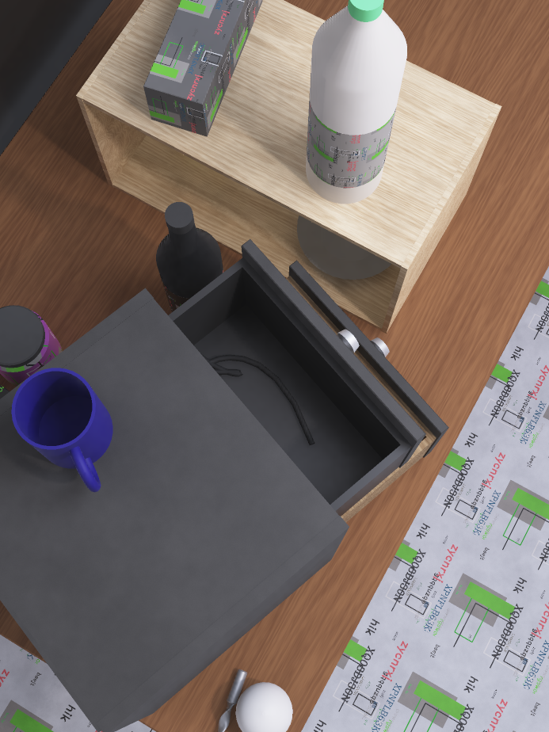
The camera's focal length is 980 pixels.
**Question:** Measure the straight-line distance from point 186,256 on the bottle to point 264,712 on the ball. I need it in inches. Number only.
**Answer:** 20.7

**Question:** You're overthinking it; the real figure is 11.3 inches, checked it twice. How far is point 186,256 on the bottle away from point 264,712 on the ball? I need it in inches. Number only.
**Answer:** 11.3

